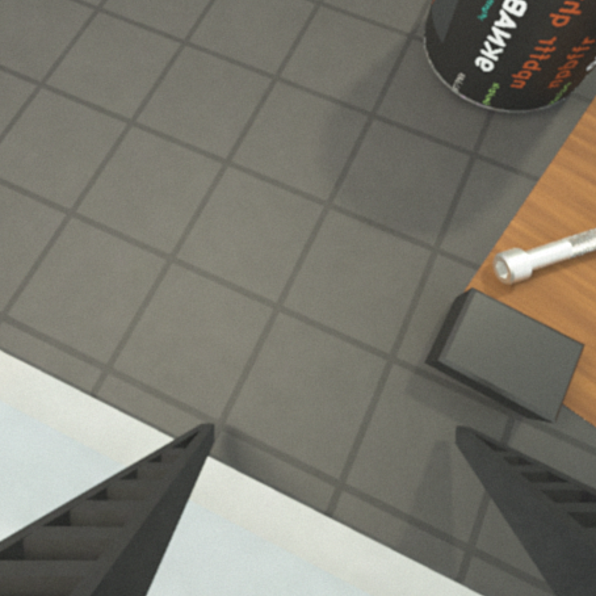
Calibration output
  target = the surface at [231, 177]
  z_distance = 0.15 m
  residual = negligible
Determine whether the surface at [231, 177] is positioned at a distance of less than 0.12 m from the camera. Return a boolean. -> false
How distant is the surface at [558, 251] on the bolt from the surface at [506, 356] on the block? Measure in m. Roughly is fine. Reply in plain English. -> The Euclidean distance from the surface at [506, 356] on the block to the surface at [558, 251] on the bolt measures 0.05 m.
